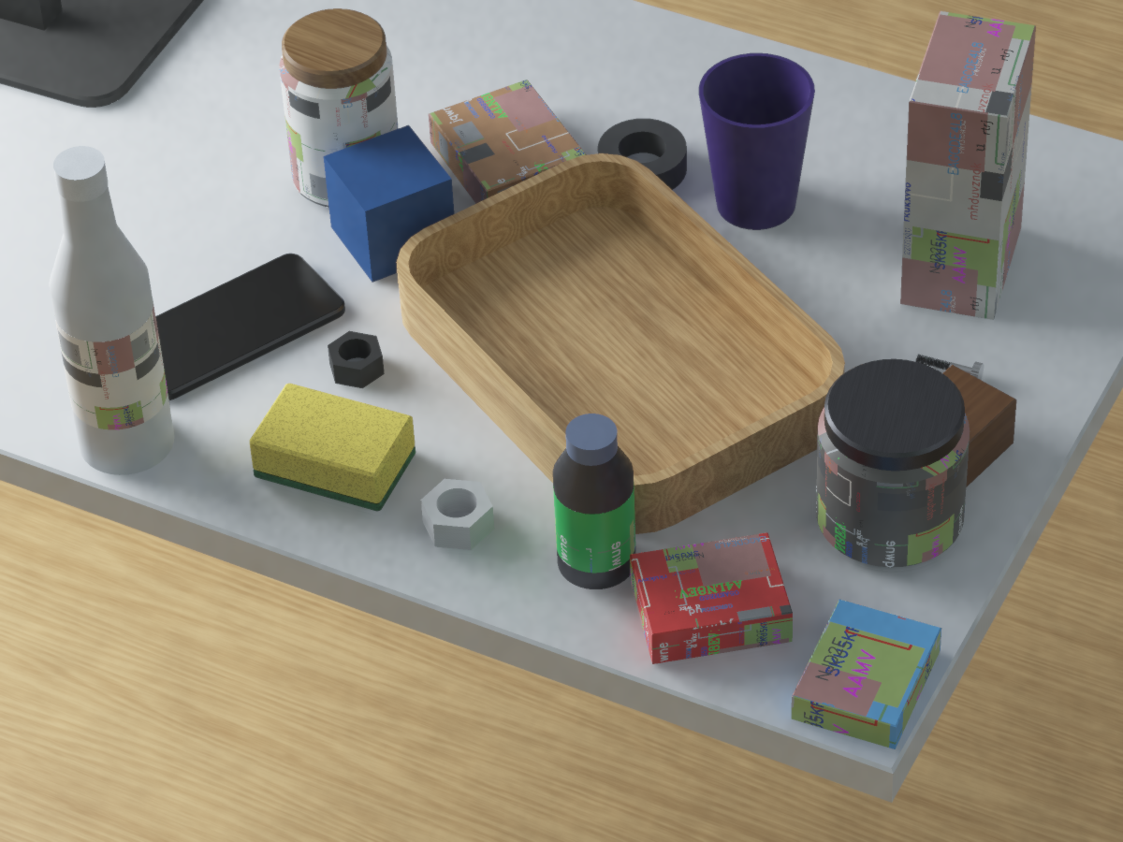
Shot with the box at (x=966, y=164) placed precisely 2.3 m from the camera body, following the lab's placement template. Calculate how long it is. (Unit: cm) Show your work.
Depth = 230.0 cm, as given
Edges: (954, 313), (976, 17)
Span in pixels = √((976 − 954)² + (313 − 17)²) = 297 px
Focal length ≈ 3610 px
True span = depth × span in pixels ÷ focal length = 230.0 × 297 ÷ 3610 = 18.9 cm
